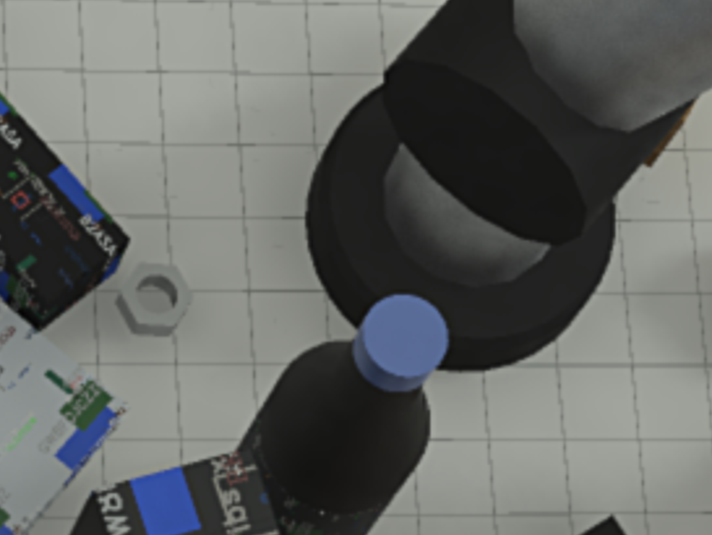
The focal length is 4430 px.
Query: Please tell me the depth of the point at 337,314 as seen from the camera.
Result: 5.8 feet
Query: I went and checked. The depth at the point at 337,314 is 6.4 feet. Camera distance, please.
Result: 6.4 feet
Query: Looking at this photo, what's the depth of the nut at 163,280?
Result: 6.3 feet
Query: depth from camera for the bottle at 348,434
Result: 5.7 feet
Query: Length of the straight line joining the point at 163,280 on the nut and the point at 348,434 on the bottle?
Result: 0.7 feet
